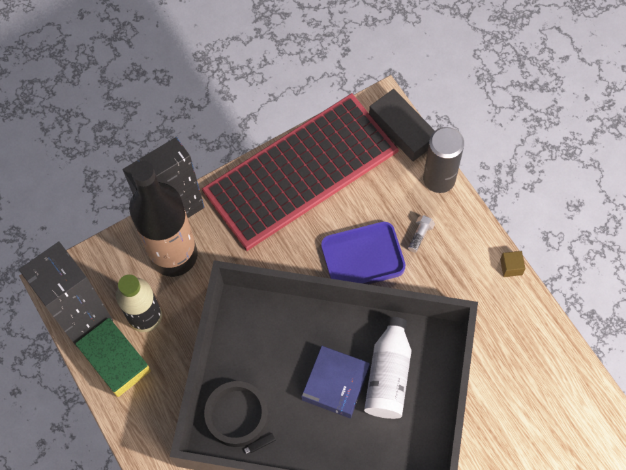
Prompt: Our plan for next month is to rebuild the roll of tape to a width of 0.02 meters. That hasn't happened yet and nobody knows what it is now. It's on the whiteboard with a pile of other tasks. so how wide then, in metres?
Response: Maybe 0.09 meters.

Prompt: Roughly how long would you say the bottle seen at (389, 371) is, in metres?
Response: About 0.15 meters.

